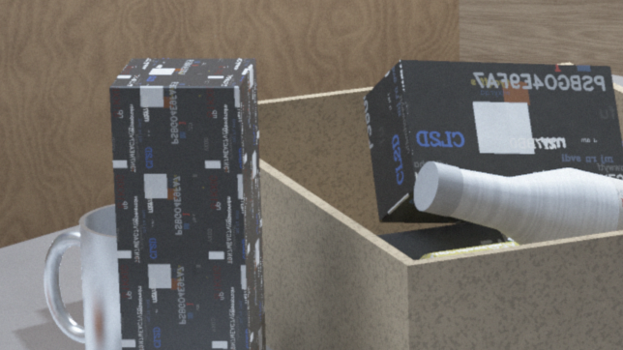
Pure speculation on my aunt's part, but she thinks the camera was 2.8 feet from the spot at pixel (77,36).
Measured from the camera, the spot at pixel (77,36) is 8.1 feet away.
